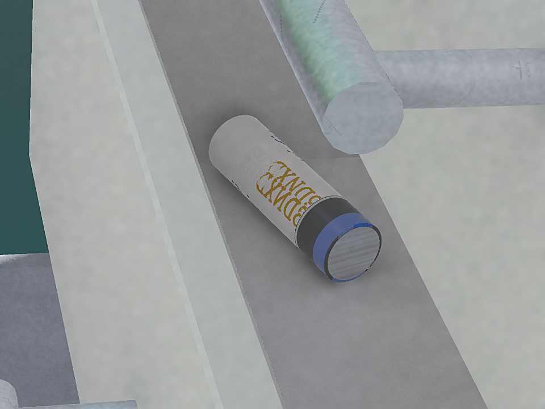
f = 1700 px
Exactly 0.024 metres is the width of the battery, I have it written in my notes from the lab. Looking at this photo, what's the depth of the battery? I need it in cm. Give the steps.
Physical span = 2.4 cm (your figure)
Edge pixels: (271, 221), (317, 174)
Span in pixels = √((317 - 271)² + (221 - 174)²) = 66 px
Depth = focal length · physical span / span in pixels = 1700 · 2.4 / 66 = 61.8 cm
